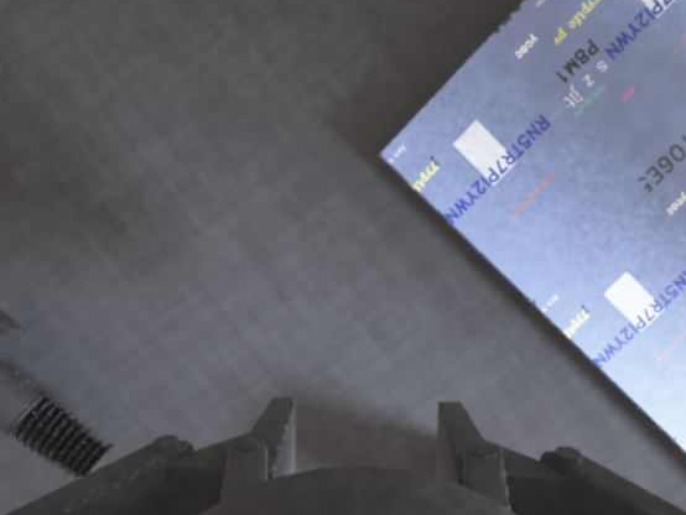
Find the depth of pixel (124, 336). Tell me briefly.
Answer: The z-distance from the camera to pixel (124, 336) is 19.7 centimetres.
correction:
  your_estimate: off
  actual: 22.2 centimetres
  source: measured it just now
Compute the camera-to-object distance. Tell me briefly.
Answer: Pixel (124, 336) sits 22.2 centimetres from the camera.
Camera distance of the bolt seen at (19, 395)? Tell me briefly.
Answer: The camera sees the bolt seen at (19, 395) at a depth of 19.8 centimetres.
